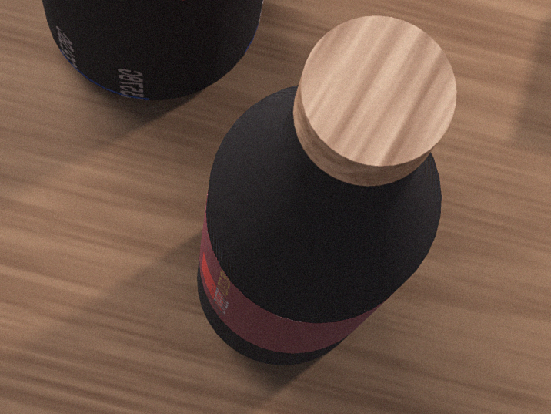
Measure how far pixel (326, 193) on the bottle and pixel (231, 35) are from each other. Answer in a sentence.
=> Measured point to point, pixel (326, 193) on the bottle and pixel (231, 35) are 6.9 inches apart.
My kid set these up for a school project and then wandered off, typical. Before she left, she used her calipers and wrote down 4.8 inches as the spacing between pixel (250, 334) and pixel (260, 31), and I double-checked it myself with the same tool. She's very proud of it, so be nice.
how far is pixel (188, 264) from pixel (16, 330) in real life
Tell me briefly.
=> Pixel (16, 330) and pixel (188, 264) are 2.3 inches apart.
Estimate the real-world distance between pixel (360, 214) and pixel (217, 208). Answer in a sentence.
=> A straight line from pixel (360, 214) to pixel (217, 208) would be 2 inches long.
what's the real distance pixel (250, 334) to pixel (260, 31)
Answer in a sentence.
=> The direct distance between pixel (250, 334) and pixel (260, 31) works out to 4.8 inches.
